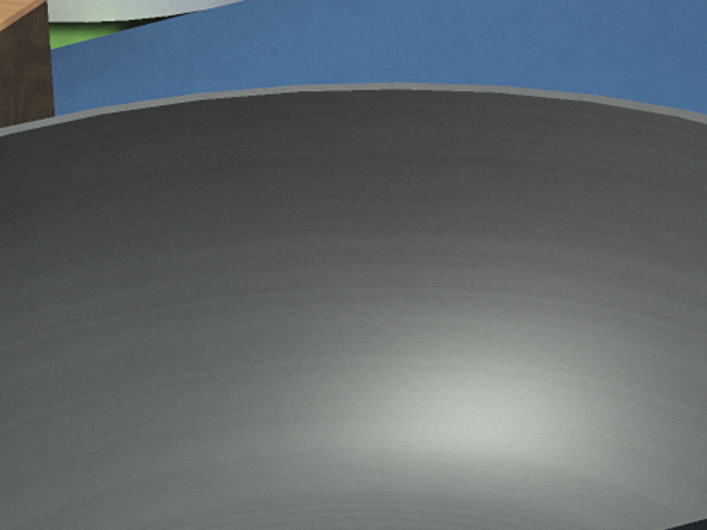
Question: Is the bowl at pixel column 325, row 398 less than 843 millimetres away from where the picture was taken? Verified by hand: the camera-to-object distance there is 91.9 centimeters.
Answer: No

